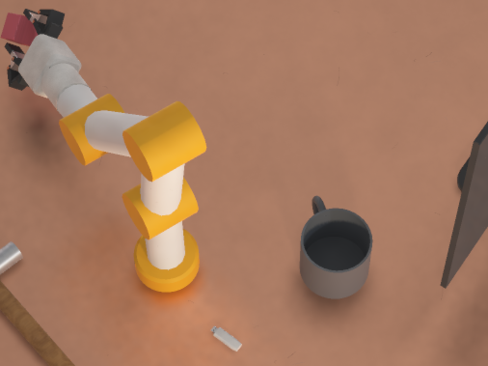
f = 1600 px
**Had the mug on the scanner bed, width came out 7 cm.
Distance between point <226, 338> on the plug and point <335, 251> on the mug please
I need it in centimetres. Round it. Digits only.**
14

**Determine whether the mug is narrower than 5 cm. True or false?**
false

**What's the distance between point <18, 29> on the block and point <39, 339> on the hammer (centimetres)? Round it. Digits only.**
32

